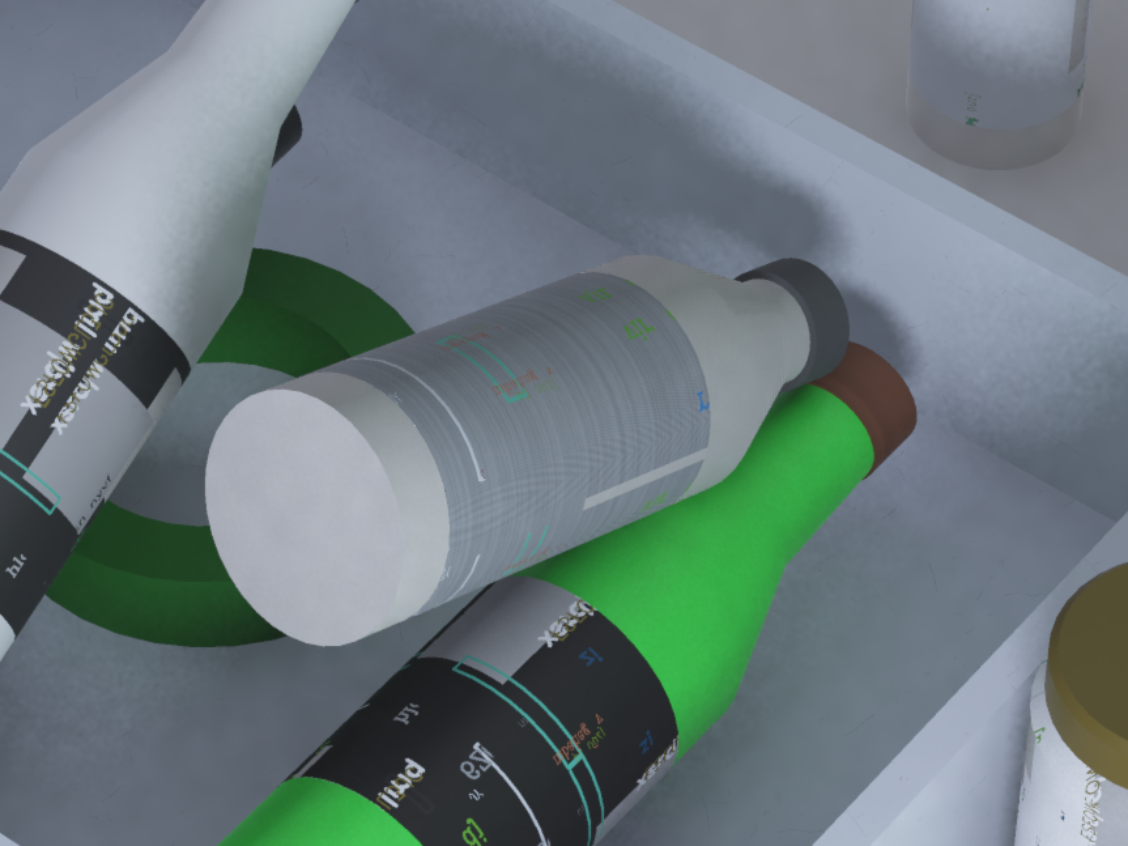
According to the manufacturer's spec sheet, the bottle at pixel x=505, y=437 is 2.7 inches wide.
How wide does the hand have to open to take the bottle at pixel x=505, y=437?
2.7 inches
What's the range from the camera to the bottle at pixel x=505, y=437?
56.3 inches
